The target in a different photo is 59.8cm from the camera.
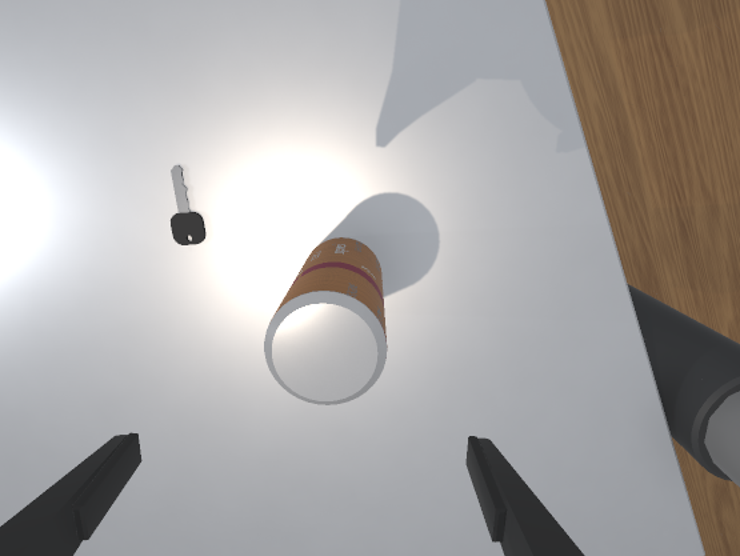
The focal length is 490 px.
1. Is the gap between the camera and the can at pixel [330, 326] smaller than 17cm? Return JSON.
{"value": false}
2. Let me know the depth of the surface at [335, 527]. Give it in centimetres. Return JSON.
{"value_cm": 39}
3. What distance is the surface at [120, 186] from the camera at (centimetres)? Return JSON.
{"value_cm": 32.1}
